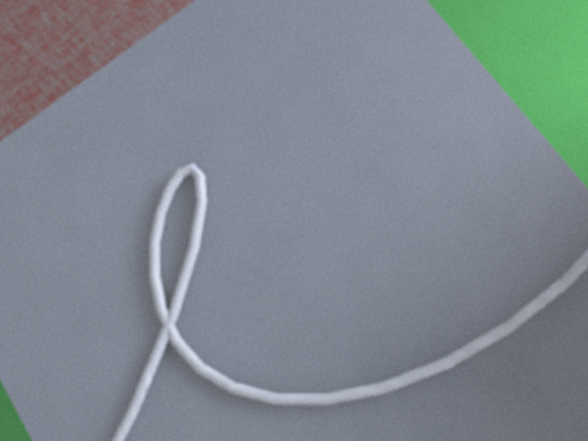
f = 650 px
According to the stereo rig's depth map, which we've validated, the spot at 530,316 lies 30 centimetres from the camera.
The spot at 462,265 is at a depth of 31.3 centimetres.
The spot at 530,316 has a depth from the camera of 30 centimetres.
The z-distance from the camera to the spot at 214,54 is 35.2 centimetres.
